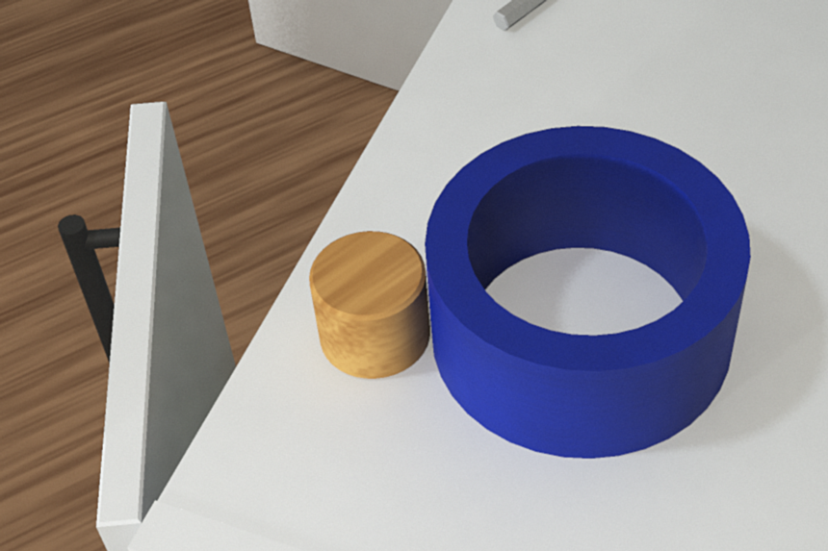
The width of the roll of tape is 97mm.
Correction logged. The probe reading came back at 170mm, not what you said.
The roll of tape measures 170mm across.
